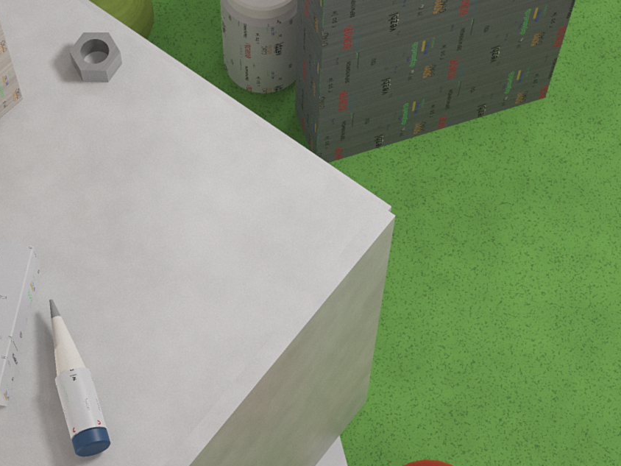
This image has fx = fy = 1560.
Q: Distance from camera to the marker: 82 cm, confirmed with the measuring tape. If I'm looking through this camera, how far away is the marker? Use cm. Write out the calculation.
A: Distance from the camera = 82.0 cm (given)
Answer: 82.0 cm
